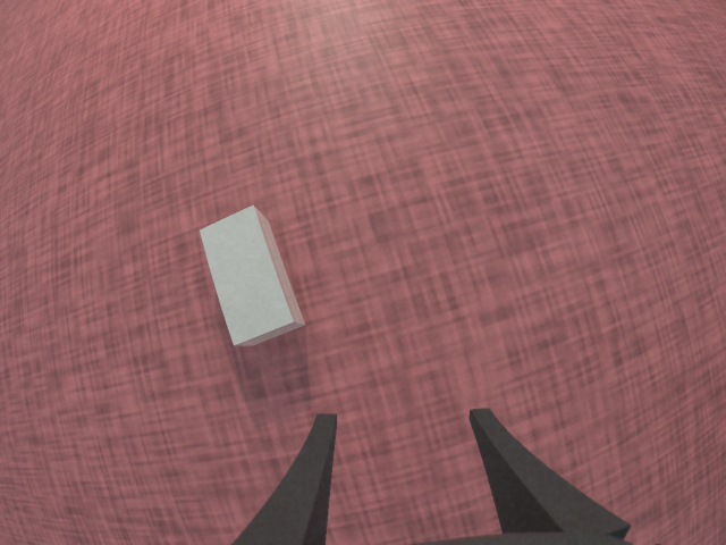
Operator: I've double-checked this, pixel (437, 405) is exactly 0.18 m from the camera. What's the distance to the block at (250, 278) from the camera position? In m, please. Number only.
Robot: 0.172
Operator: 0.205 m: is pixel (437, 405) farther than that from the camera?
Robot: No.
